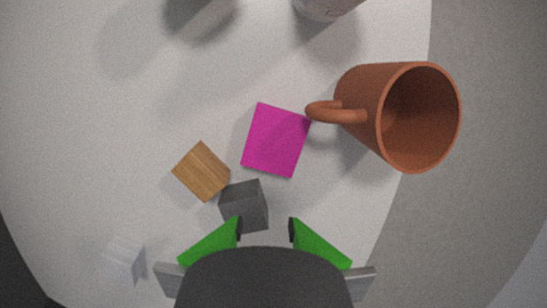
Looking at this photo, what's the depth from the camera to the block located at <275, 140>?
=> Around 19.9 centimeters.
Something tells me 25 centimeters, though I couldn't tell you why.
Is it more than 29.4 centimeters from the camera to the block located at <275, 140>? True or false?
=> False
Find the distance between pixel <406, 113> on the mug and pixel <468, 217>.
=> Just about 181.7 centimeters.
